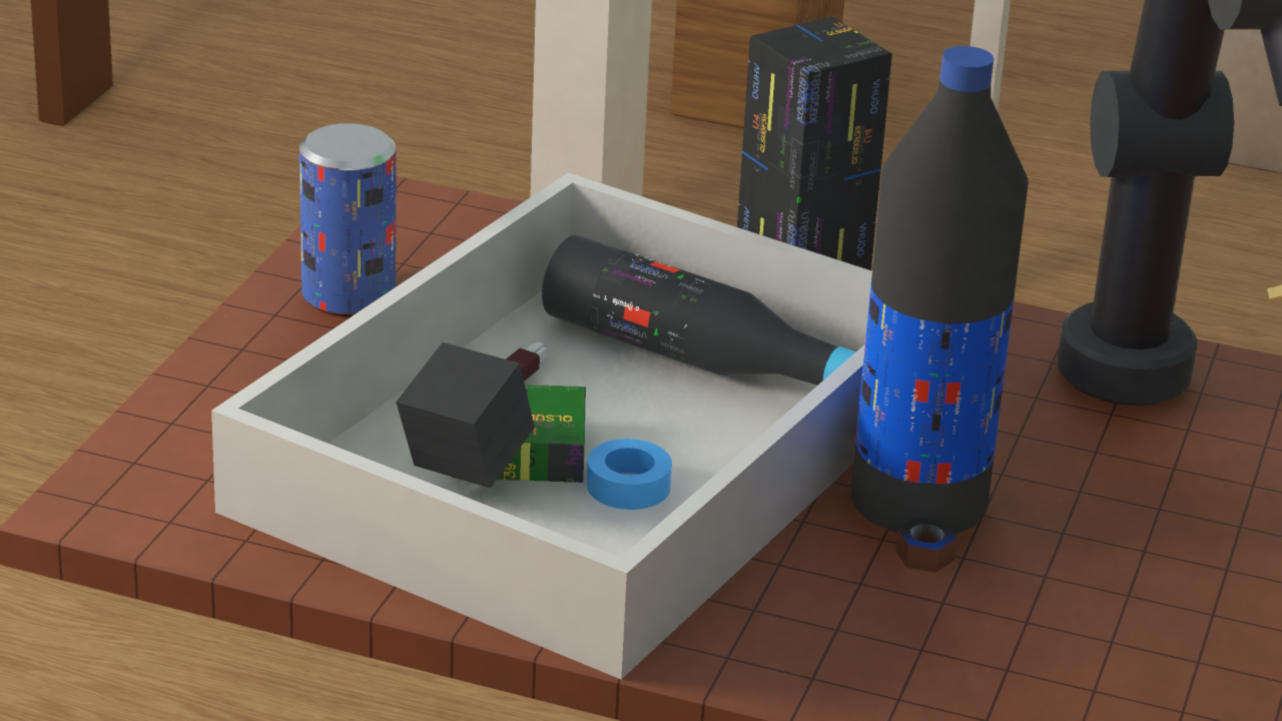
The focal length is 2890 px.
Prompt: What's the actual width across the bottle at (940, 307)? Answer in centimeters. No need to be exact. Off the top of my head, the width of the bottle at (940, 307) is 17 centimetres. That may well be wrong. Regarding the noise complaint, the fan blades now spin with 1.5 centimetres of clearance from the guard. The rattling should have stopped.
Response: 9 centimetres

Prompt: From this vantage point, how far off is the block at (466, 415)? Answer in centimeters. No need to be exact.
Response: 177 centimetres

